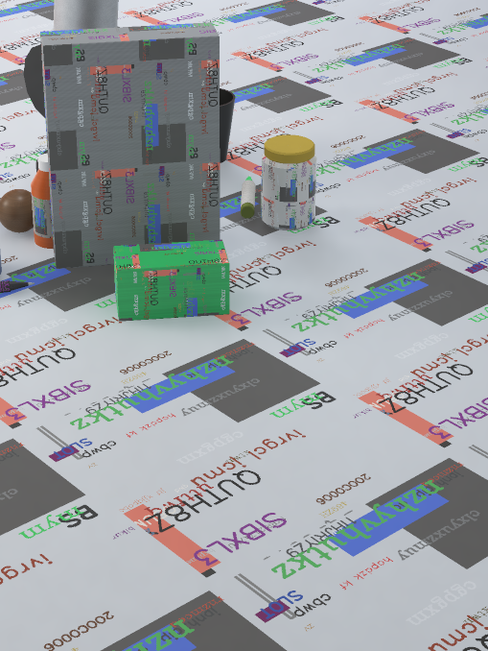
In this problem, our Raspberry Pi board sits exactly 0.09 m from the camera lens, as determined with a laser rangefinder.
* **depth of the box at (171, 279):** 1.69 m
